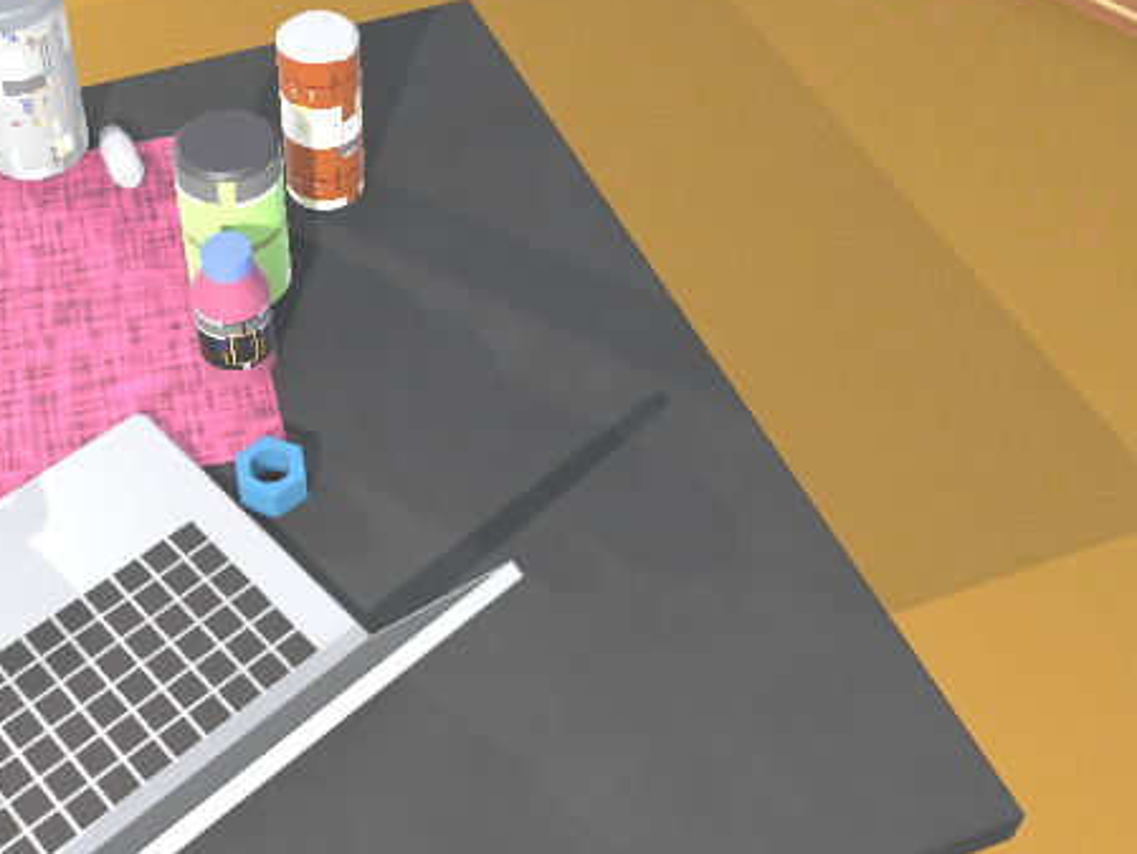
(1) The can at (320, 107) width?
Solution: 0.051 m
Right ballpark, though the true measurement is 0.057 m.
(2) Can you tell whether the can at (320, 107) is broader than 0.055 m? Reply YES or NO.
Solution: YES
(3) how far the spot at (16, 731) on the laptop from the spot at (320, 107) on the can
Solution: 0.48 m
